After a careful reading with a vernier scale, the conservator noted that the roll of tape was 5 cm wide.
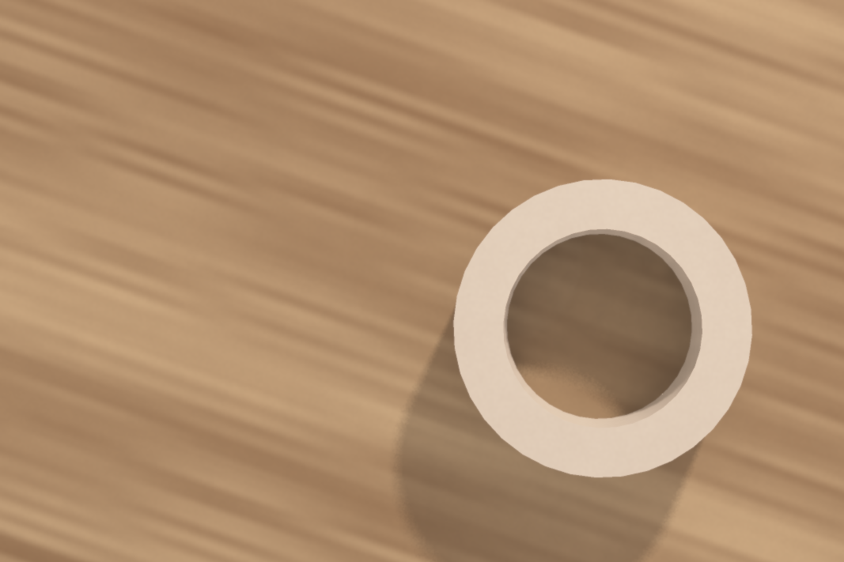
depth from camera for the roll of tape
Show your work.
Real size ≈ 5.0 cm, as given
Edges: (469, 262), (735, 394)
Apparent size = √((735 − 469)² + (394 − 262)²) = 297 px
Focal length ≈ 1560 px
Distance from the camera = focal length × real size ÷ apparent size = 1560 × 5.0 ÷ 297 = 26.3 cm
